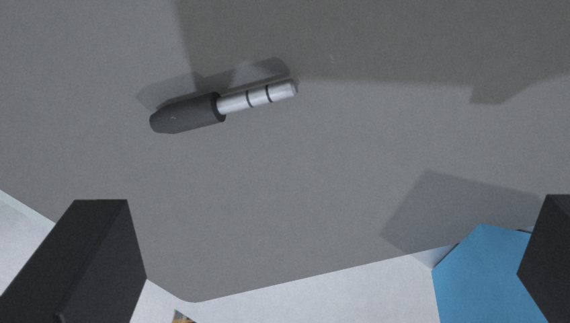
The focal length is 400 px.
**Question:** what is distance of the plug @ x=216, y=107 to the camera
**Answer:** Approx. 5.7 inches

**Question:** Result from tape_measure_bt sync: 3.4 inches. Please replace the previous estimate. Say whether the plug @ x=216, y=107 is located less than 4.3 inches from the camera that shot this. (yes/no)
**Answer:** Yes

